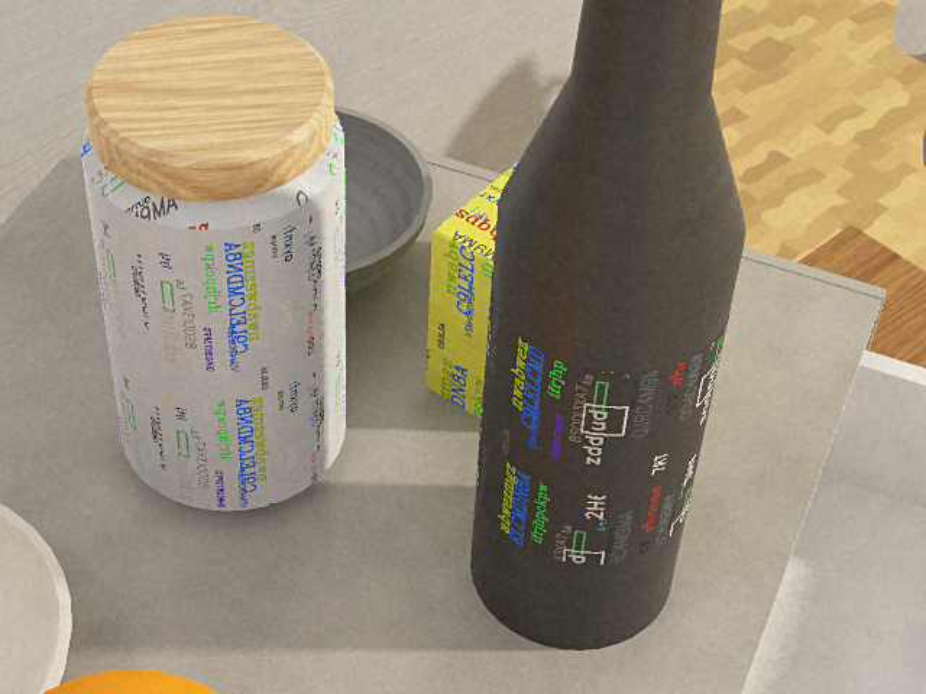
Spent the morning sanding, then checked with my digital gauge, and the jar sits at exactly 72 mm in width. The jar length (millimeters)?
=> 157 millimeters
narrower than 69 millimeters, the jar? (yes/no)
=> no
